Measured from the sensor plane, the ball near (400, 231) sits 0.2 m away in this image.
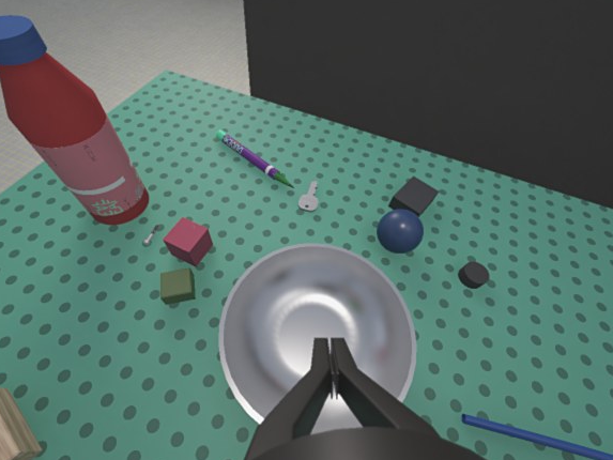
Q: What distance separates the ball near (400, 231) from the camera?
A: 0.2 m
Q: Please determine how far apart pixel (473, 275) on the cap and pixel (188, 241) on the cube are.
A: 0.192 m
